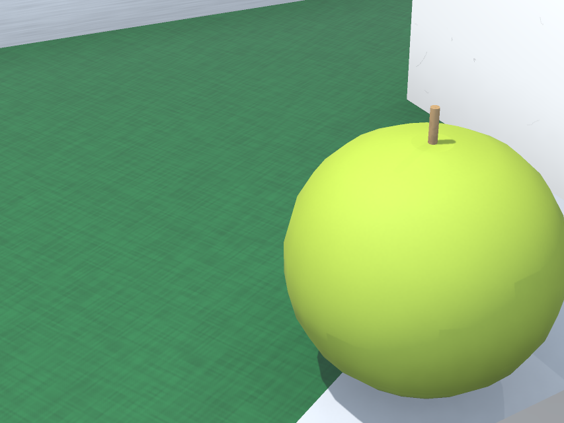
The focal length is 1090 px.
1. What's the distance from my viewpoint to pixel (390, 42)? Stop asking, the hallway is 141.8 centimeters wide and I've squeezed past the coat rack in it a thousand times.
about 53.4 centimeters
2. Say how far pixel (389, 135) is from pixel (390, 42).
about 25.2 centimeters
